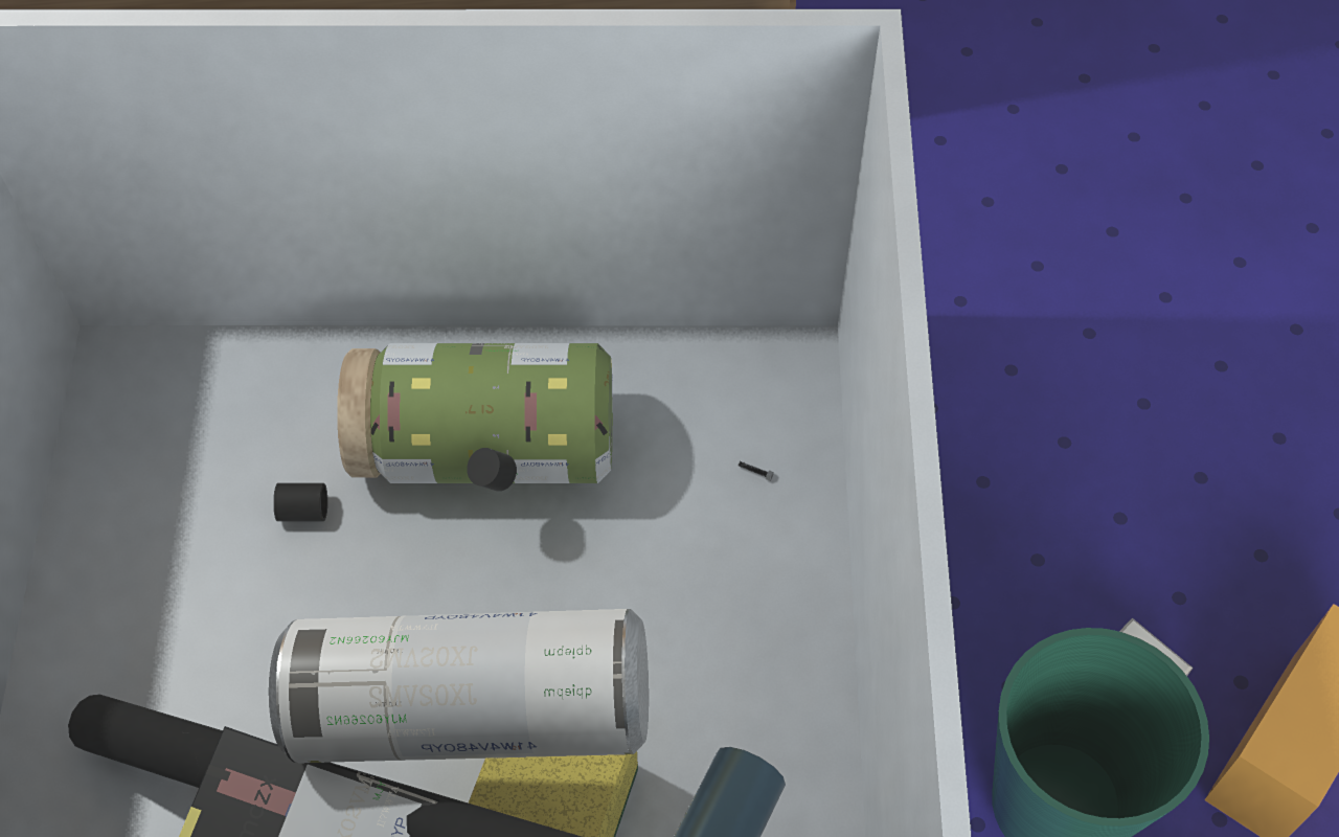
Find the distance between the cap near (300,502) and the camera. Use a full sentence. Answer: The range from the camera to the cap near (300,502) is 823 mm.
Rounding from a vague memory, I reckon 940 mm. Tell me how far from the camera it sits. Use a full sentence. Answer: The cap near (300,502) sits 823 mm from the camera.
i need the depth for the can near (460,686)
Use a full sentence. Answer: In camera coordinates, the can near (460,686) has a depth of 631 mm.
